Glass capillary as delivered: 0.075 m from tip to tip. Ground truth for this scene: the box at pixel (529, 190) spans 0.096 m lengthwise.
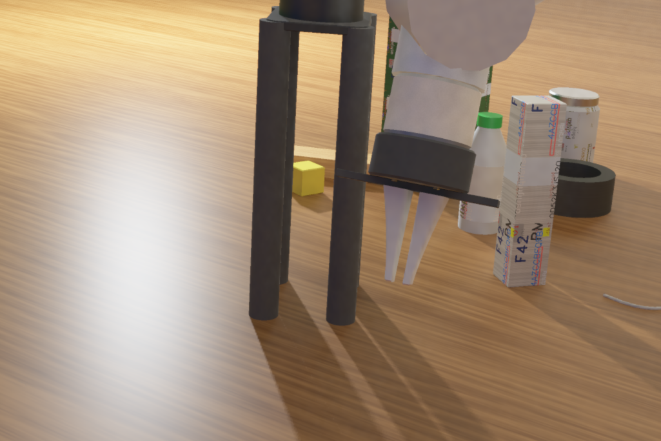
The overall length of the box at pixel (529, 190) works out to 0.096 m.
